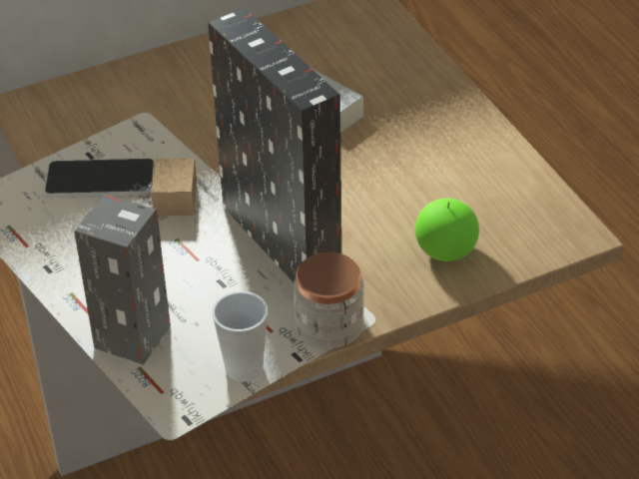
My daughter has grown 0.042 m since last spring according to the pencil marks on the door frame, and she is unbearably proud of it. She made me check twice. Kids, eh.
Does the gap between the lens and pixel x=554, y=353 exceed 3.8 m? no
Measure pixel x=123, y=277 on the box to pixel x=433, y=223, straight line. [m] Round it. 0.4
